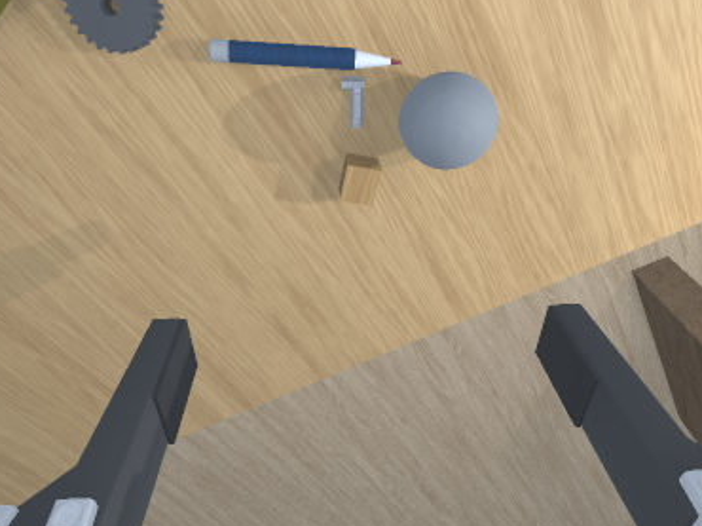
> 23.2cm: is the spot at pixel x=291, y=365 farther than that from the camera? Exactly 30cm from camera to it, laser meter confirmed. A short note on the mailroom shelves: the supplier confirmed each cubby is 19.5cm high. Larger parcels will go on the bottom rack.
yes
